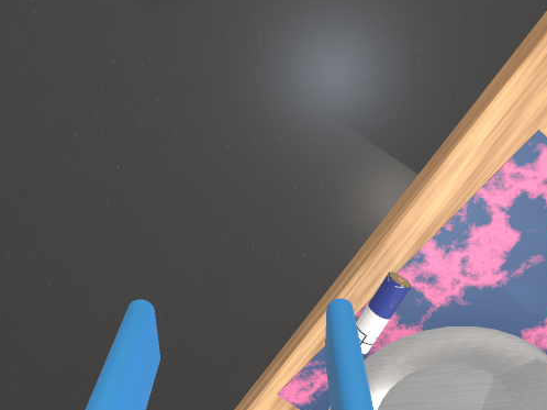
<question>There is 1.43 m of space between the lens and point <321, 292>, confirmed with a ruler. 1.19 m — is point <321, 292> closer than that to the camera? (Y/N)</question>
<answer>N</answer>
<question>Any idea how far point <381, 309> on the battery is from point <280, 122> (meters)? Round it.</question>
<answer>0.89</answer>
